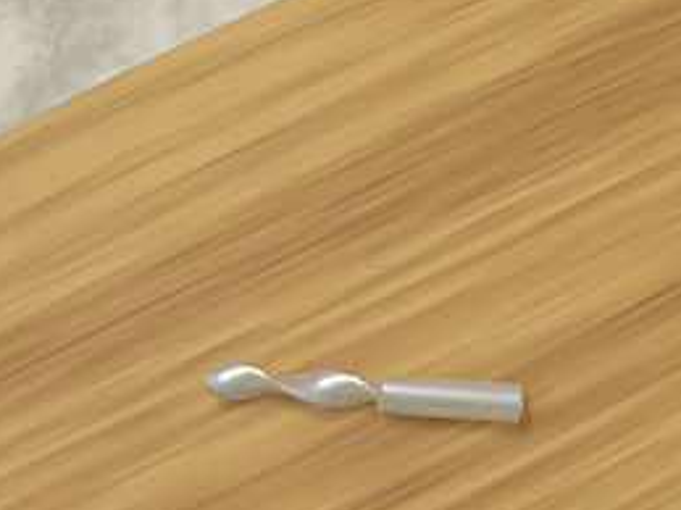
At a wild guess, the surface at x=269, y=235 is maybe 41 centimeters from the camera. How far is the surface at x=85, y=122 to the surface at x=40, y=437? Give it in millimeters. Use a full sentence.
The segment joining the surface at x=85, y=122 and the surface at x=40, y=437 has a length of 84 mm.
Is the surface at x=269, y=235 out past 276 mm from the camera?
no
